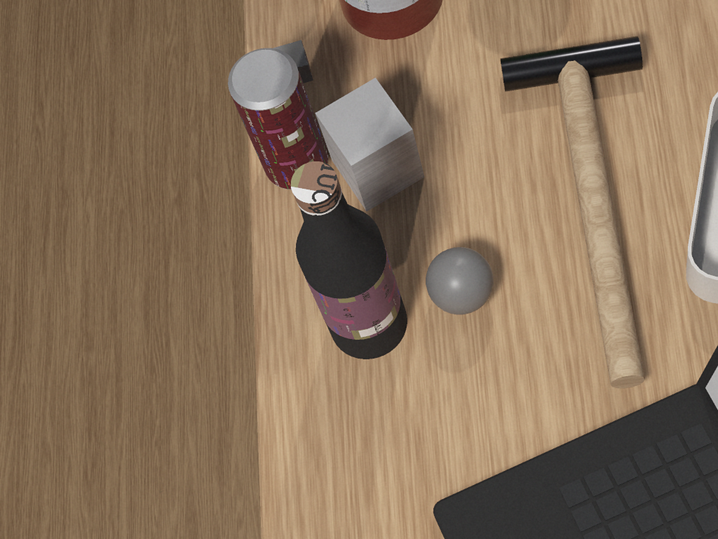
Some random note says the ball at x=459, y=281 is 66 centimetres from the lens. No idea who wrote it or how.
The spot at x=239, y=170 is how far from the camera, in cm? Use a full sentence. The camera is separated from the spot at x=239, y=170 by 219.8 centimeters.
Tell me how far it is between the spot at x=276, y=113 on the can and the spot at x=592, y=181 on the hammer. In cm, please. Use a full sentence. The spot at x=276, y=113 on the can and the spot at x=592, y=181 on the hammer are 24.6 centimeters apart.
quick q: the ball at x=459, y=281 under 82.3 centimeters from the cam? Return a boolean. false
